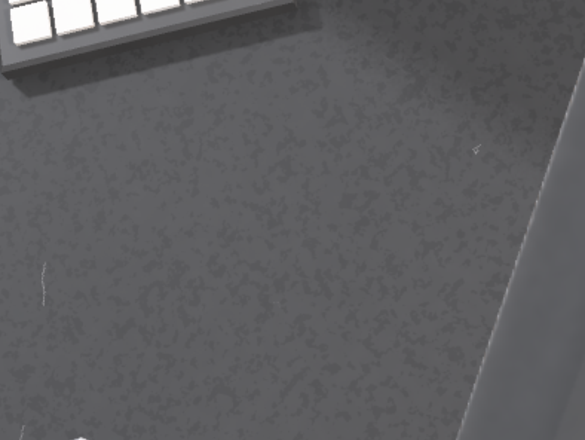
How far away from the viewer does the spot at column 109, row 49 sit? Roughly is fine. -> Approx. 83 cm
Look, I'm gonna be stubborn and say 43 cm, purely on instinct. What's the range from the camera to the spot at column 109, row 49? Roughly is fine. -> Approx. 83 cm
